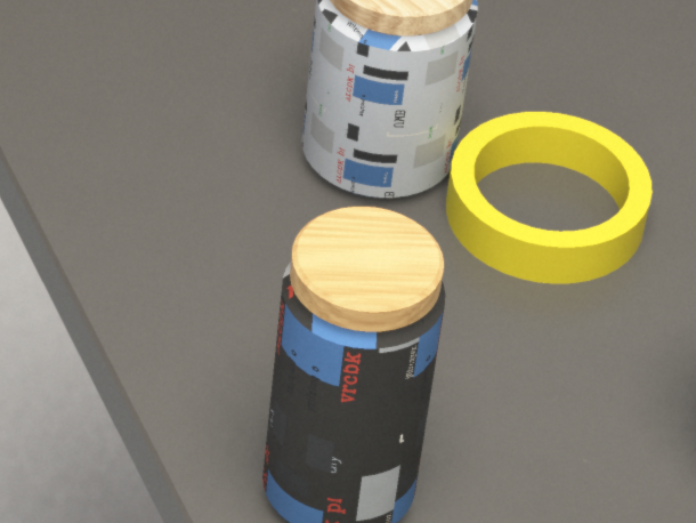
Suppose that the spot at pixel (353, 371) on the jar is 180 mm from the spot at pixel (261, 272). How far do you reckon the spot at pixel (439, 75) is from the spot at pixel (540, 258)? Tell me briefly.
Straight line: 87 mm.

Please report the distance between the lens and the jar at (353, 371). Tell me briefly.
The camera is 1024 mm from the jar at (353, 371).

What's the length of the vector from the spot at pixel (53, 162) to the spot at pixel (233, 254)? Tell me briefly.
94 mm

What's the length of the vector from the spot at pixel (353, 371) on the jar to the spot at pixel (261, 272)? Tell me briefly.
I get 180 mm.

